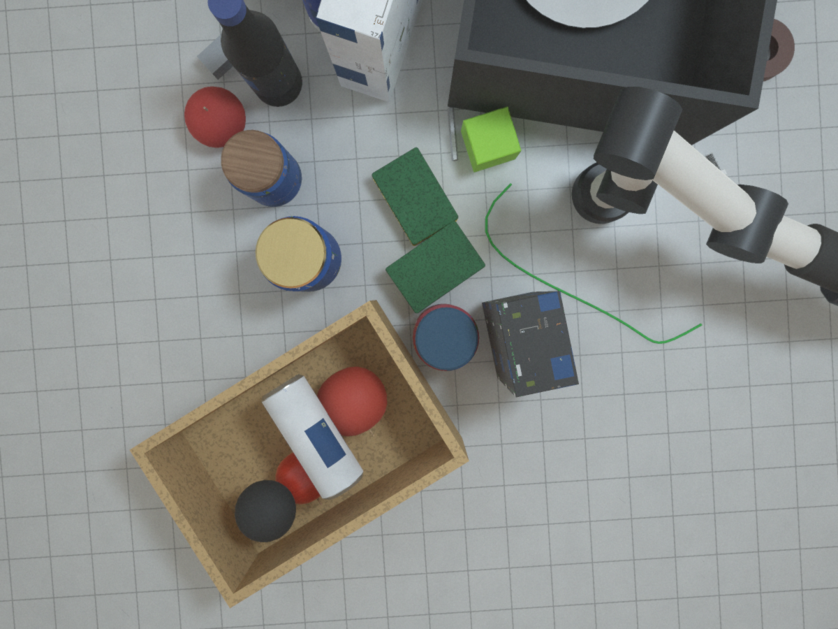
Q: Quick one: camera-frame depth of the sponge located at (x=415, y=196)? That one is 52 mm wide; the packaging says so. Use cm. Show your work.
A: Physical size = 5.2 cm (as stated)
Opposite edges: (391, 210), (437, 183)
Apparent size = sqrt((437 - 391)^2 + (210 - 183)^2) = 53 px
Focal length: about 690 px
Distance from the camera = focal length * physical size / apparent size = 690 * 5.2 / 53 = 67.7 cm
